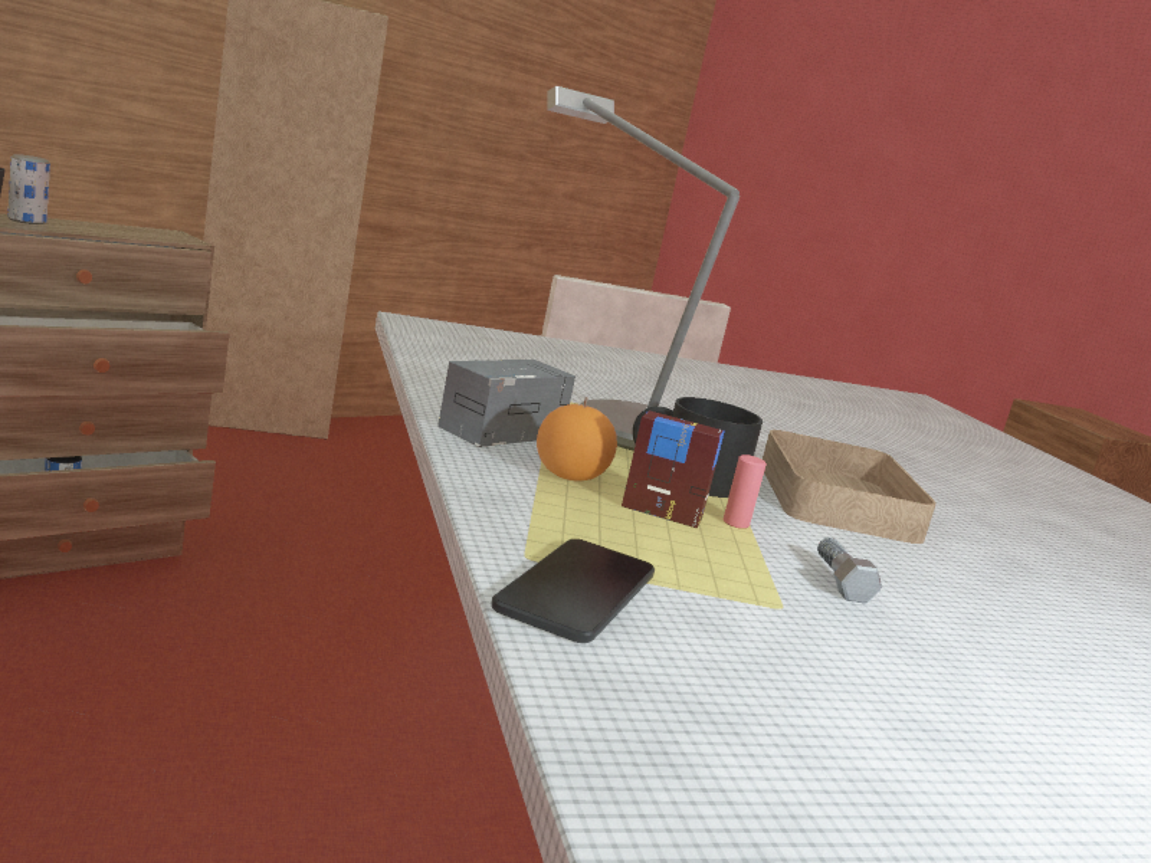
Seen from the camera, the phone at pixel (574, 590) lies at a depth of 27.6 inches.
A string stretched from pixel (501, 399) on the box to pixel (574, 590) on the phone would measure 13.4 inches.
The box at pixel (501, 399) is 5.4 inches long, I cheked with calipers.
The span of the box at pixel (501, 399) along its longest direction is 5.4 inches.
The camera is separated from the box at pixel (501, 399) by 39.3 inches.
